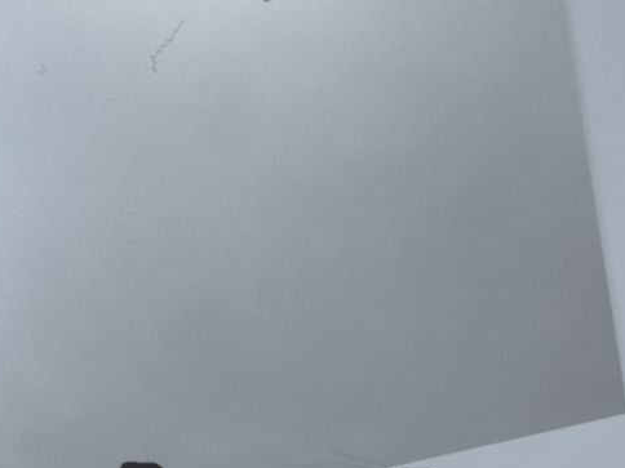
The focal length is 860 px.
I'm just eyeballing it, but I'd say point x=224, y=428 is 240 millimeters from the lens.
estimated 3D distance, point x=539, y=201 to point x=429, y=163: 30 millimeters
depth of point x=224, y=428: 256 millimeters
